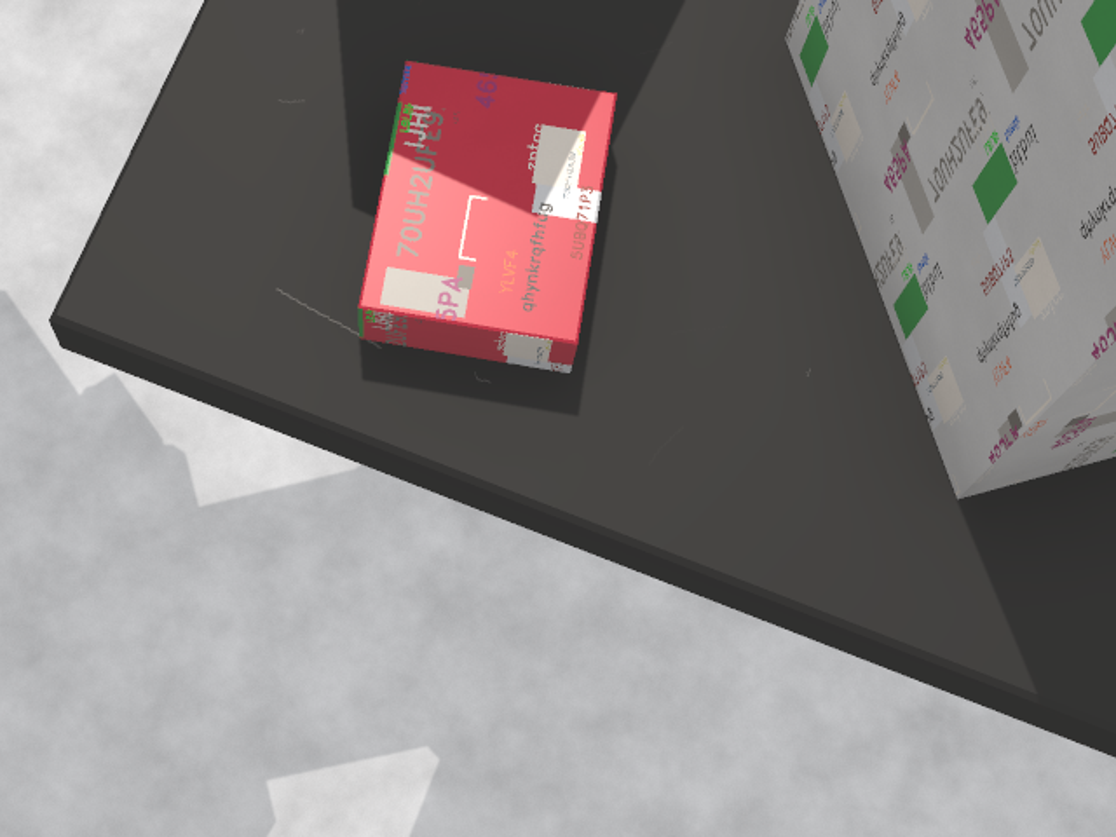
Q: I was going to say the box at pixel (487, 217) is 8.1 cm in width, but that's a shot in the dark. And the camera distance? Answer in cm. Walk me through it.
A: Actual span: about 6.4 cm
Opposite edges: (380, 198), (593, 233)
Span in pixels = sqrt((593 - 380)^2 + (233 - 198)^2) = 216 px
Focal length: about 2030 px
Distance from the camera = focal length * actual span / span in pixels = 2030 * 6.4 / 216 = 60.1 cm
